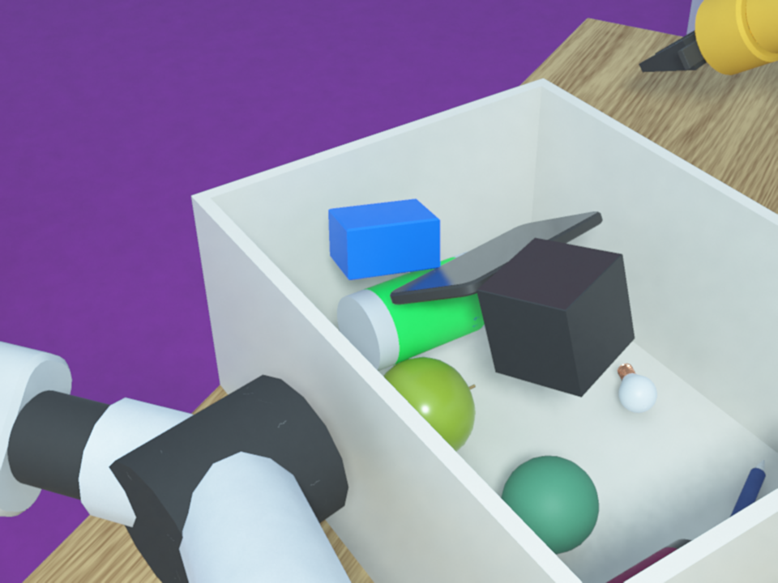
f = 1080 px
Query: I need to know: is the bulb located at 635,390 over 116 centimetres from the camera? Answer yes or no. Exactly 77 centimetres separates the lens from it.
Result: no
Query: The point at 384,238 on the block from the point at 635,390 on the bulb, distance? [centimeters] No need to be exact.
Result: roughly 22 centimetres
